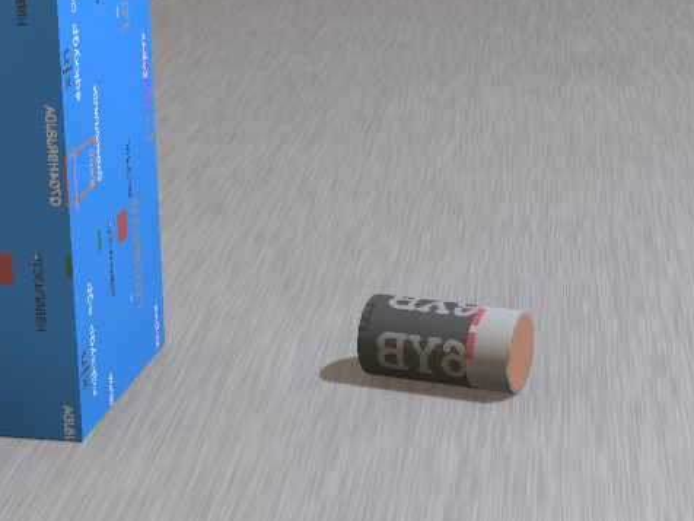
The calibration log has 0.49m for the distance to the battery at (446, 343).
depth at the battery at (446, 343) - 0.49m
